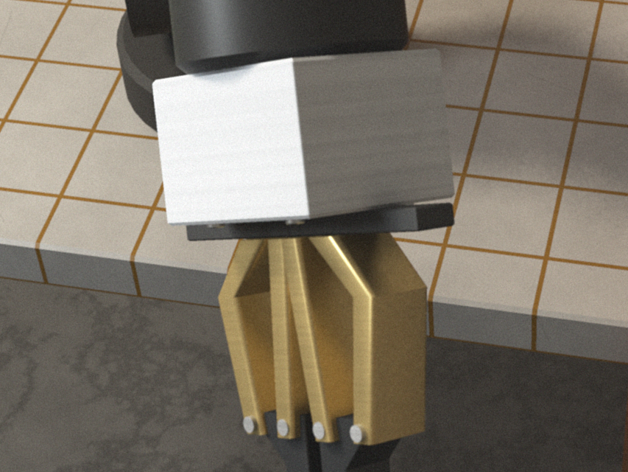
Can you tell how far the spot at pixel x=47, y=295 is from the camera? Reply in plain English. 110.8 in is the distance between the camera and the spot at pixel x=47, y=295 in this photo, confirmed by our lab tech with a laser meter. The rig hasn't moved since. The spot at pixel x=47, y=295 is at a depth of 110.8 in.
